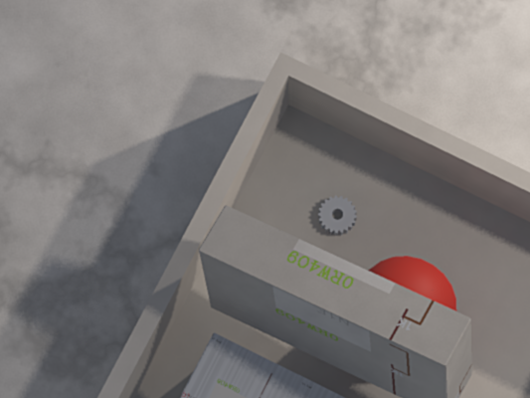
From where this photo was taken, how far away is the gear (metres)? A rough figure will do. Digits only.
2
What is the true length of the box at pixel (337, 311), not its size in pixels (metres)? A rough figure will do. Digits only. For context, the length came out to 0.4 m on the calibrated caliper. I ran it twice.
0.4
